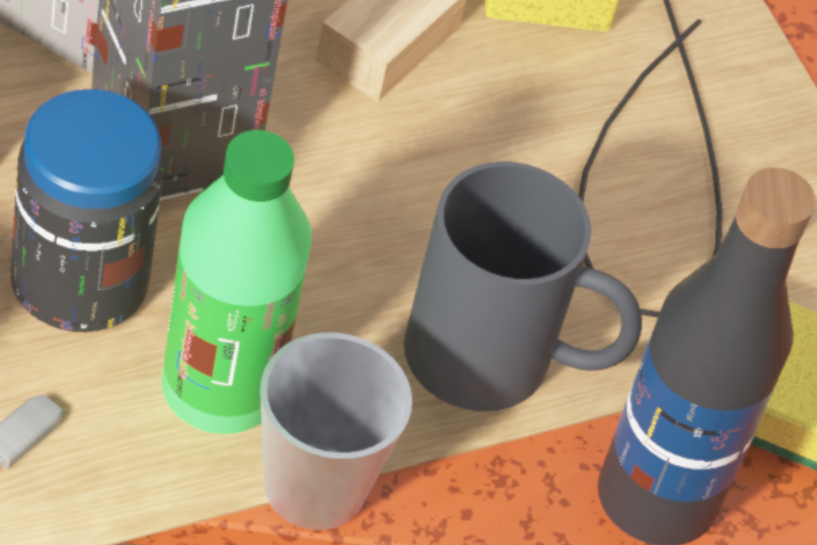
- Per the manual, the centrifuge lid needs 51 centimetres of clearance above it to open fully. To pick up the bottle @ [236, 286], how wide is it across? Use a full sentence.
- The width of the bottle @ [236, 286] is 6 centimetres.
